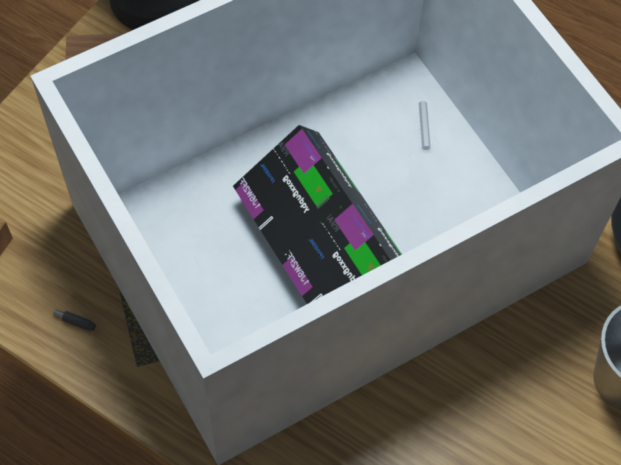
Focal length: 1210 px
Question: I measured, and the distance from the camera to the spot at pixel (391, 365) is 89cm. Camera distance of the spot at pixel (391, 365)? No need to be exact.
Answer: The camera is 89cm from the spot at pixel (391, 365).

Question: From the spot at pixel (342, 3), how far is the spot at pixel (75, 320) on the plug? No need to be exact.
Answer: It comes to 31cm.

